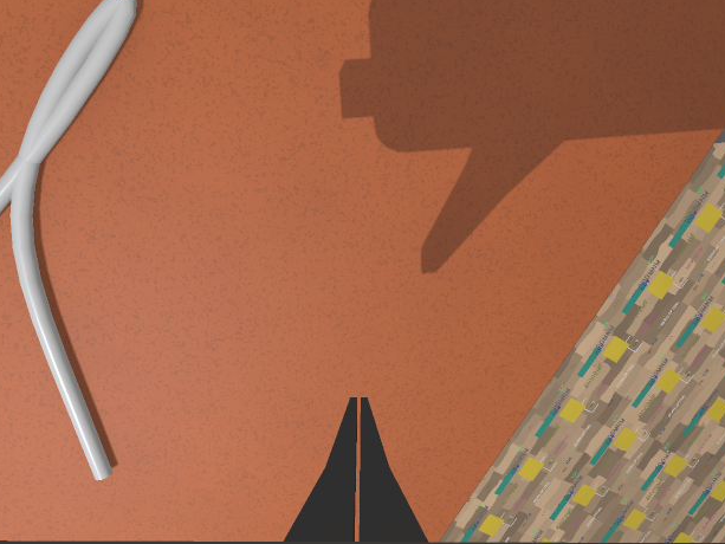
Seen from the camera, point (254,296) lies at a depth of 20 cm.
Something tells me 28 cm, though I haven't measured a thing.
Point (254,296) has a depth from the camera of 20 cm.
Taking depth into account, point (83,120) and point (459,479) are 22.6 cm apart.
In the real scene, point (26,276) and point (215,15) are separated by 11.9 cm, point to point.
